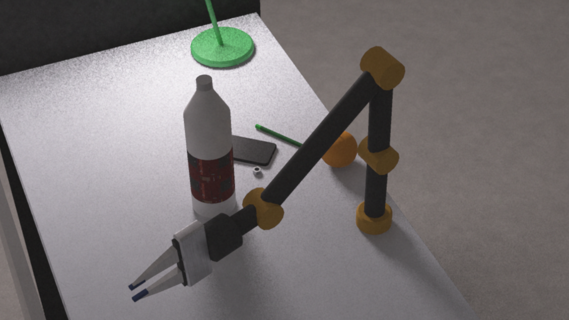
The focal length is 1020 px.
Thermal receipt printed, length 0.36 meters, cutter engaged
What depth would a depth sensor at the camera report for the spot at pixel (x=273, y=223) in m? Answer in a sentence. The depth is 1.82 meters.
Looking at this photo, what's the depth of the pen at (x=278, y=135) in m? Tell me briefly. Roughly 2.18 meters.
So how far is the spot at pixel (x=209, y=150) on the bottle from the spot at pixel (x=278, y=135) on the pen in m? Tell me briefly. Straight line: 0.32 meters.
